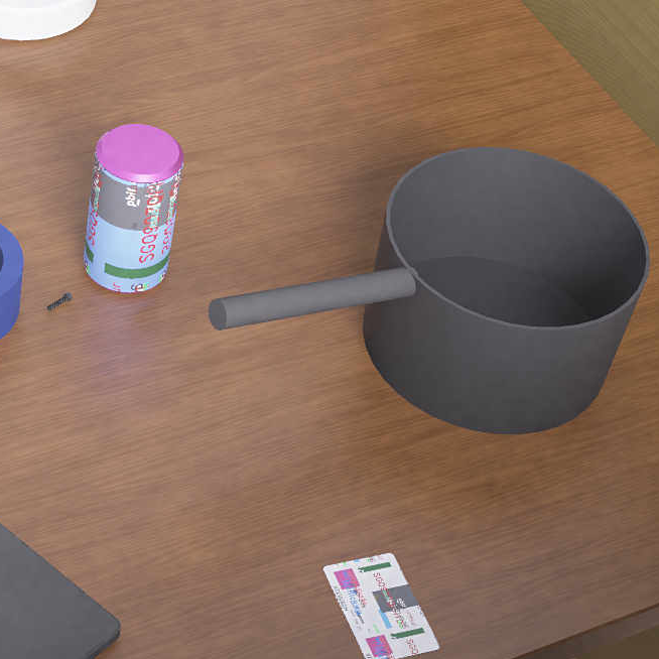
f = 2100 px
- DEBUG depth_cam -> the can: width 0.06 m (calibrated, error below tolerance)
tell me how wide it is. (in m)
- The span of the can from edge to edge is 0.06 m.
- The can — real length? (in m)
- The overall length of the can works out to 0.12 m.
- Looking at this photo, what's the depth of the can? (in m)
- The z-distance from the camera to the can is 1.46 m.
